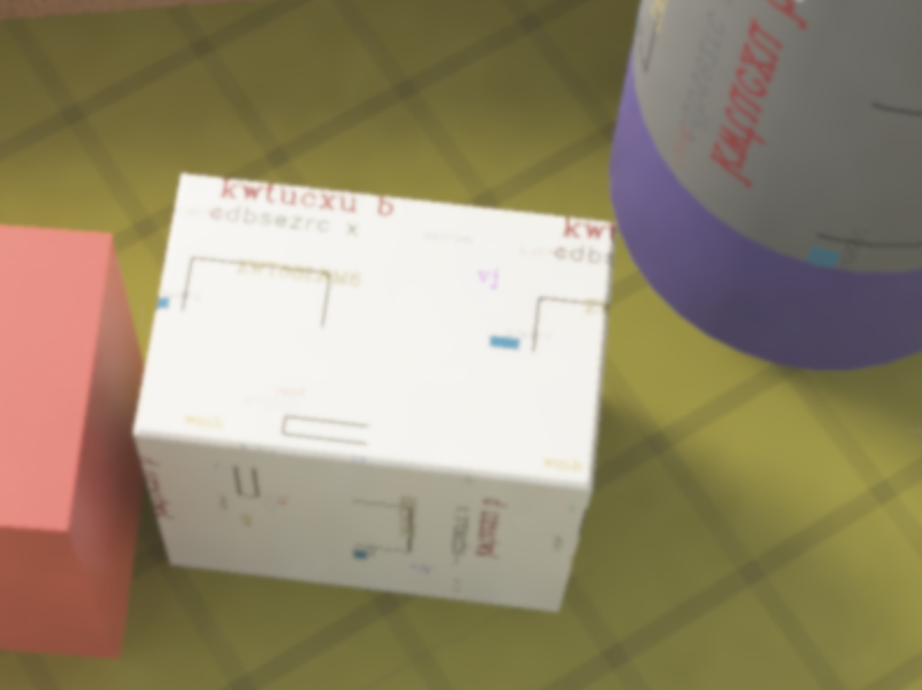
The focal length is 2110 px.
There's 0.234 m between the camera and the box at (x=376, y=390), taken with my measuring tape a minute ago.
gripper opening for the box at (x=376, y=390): 0.05 m.
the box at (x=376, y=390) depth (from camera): 0.234 m.
